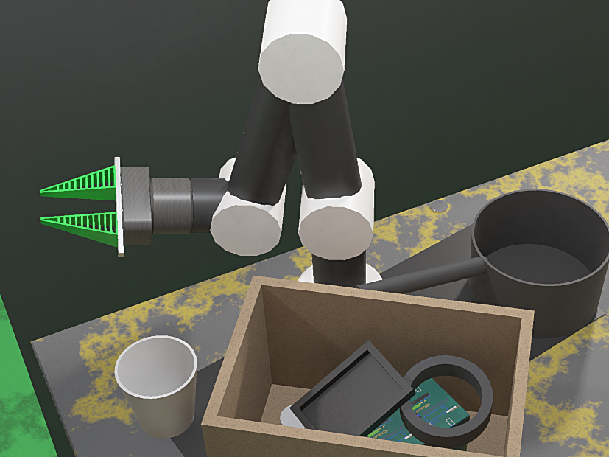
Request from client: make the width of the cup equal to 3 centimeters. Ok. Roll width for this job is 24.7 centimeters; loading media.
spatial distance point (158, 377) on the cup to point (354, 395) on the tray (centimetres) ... 24.9
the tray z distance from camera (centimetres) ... 116
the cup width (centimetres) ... 8.5
